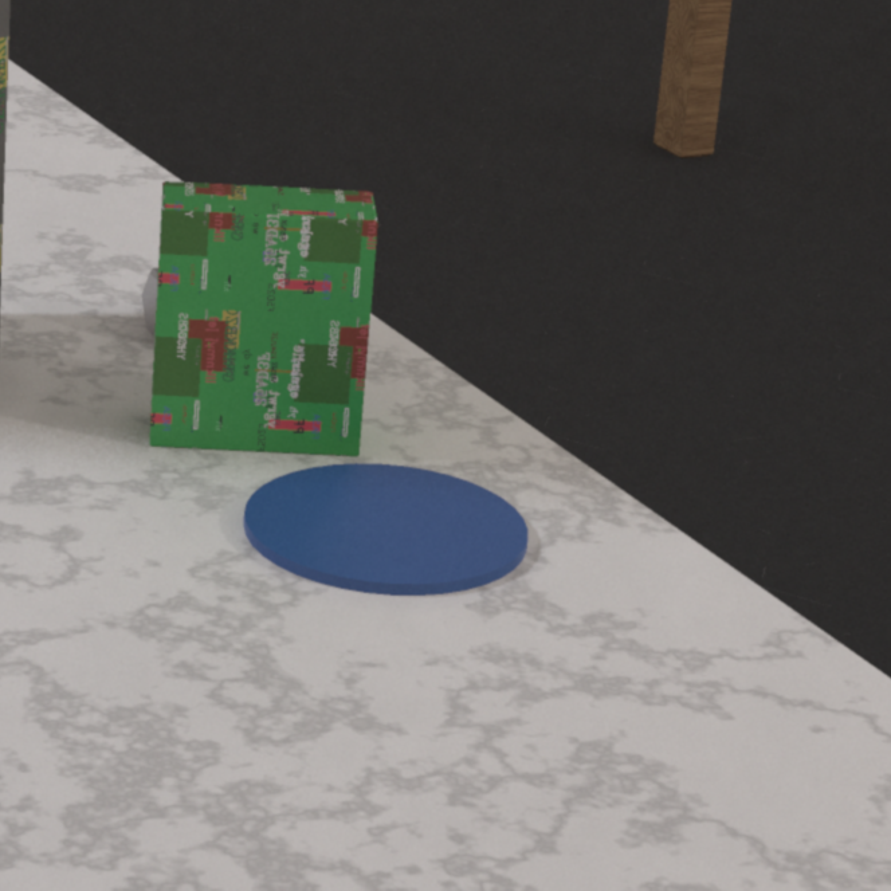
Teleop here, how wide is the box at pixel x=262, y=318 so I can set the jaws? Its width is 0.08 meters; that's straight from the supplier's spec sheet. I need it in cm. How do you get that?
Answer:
True span: about 8.0 cm (as stated)
There's nothing to calculate: the width is 8.0 cm.
